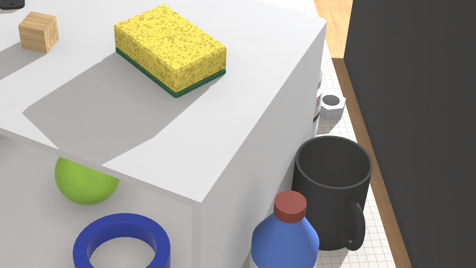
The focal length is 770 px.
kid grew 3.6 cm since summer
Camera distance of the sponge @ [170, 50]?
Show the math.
Actual size ≈ 6.9 cm
Endpoints: (148, 76), (191, 22)
Size in pixels = sqrt((191 - 148)^2 + (76 - 22)^2) = 69 px
Depth = focal length * actual size / size in pixels = 770 * 6.9 / 69 = 77.0 cm
